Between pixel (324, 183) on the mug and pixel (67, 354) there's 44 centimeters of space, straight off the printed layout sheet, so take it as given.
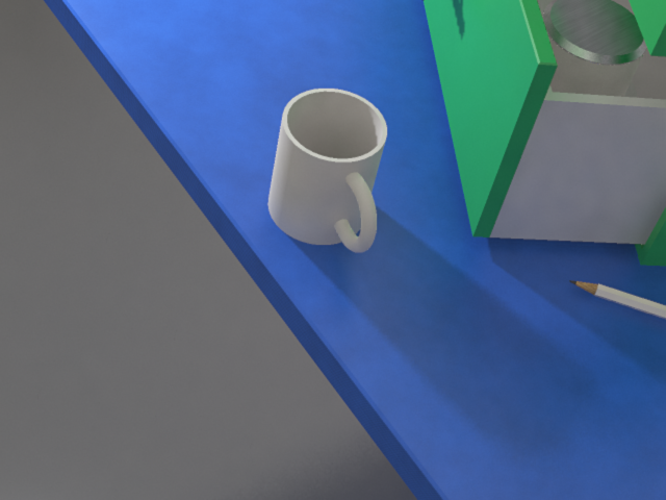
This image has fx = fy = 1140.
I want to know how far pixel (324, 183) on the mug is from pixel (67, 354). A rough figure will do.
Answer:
44 centimeters
